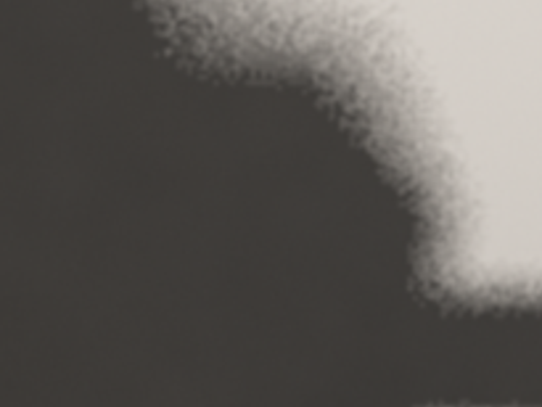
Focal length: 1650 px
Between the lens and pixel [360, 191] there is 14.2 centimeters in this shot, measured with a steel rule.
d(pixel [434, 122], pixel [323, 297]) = 2 centimeters
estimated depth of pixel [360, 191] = 14.2 centimeters
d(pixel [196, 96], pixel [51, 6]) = 1.4 centimeters
